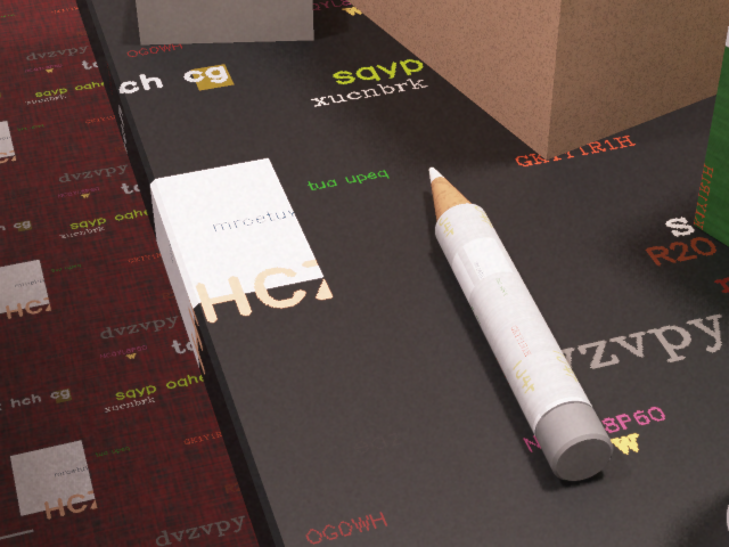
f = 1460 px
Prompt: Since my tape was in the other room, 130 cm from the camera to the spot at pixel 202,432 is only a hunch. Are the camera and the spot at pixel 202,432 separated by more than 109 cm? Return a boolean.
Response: True

